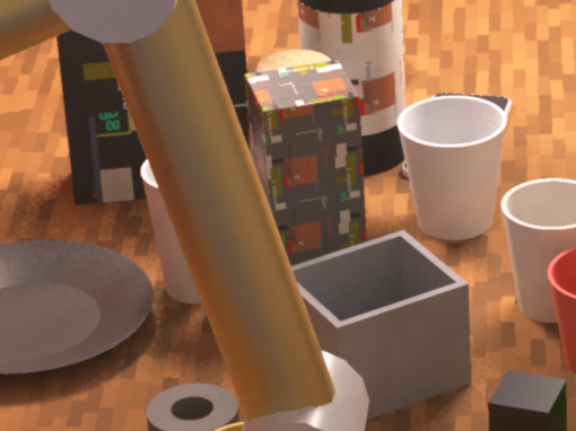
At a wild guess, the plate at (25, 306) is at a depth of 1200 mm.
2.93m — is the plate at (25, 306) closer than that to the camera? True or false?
True

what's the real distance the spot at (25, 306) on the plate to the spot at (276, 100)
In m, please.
0.28m

